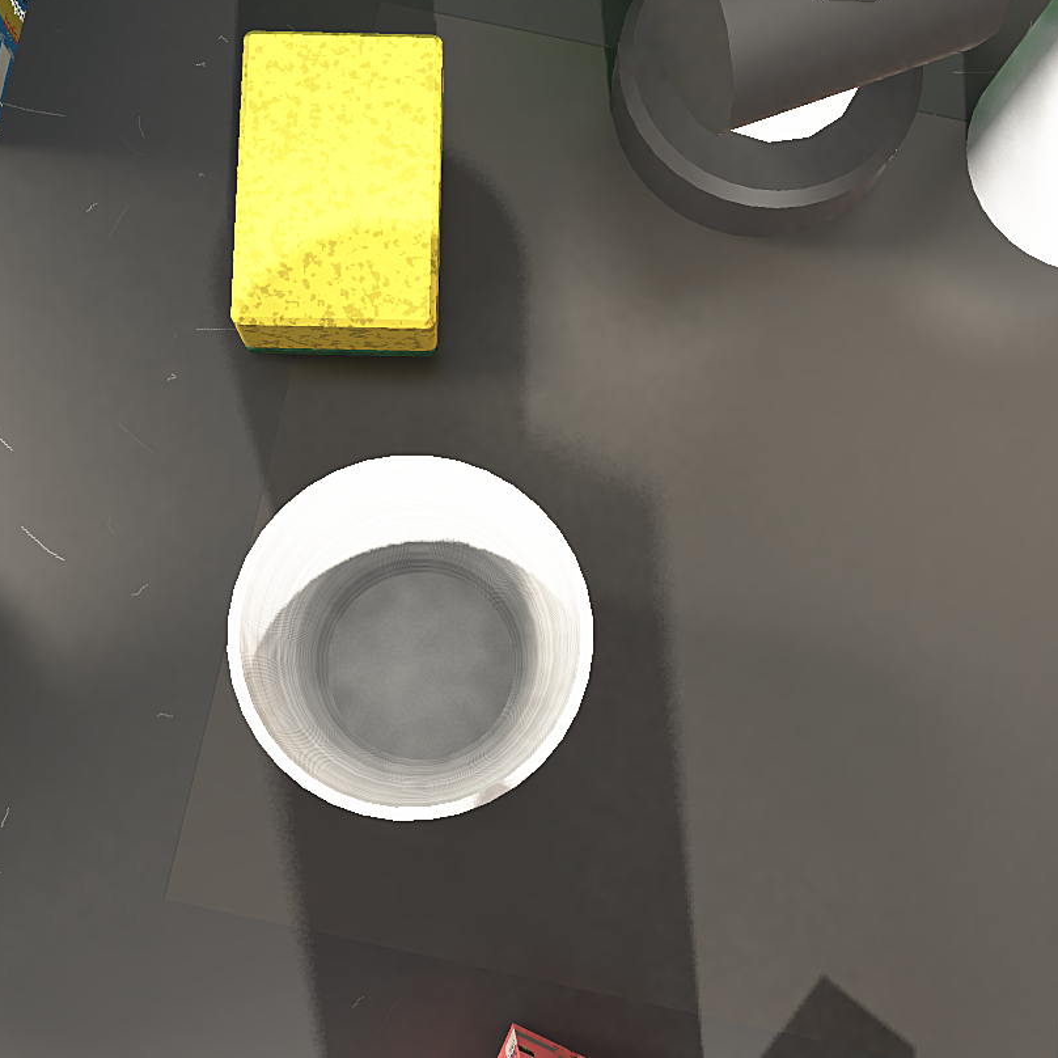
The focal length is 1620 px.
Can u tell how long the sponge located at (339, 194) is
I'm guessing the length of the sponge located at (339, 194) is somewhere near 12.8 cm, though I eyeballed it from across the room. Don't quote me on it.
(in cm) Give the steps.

Depth ≈ 50.4 cm
Edges: (334, 353), (341, 32)
Apparent size = √((341 - 334)² + (353 - 32)²) = 321 px
Physical size = depth × apparent size / focal length = 50.4 × 321 / 1620 = 10.0 cm
